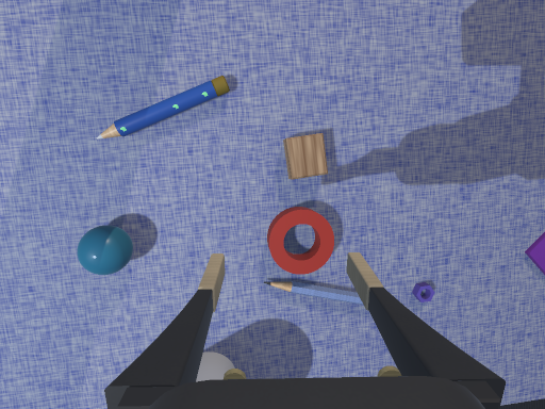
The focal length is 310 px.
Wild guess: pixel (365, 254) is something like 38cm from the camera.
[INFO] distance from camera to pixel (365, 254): 29cm
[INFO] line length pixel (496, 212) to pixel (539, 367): 18.1cm
